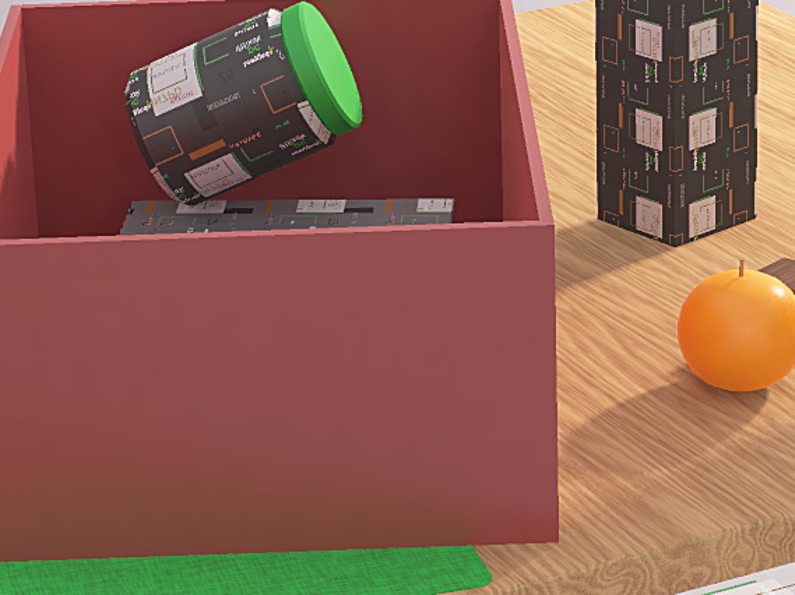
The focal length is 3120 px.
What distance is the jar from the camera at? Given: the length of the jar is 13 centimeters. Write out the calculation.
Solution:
Real size = 13.0 cm (given)
Opposite edges: (140, 148), (345, 57)
Size in the image = √((345 - 140)² + (148 - 57)²) = 224 px
Depth = focal length · real size / size in the image = 3120 · 13.0 / 224 = 181.1 cm
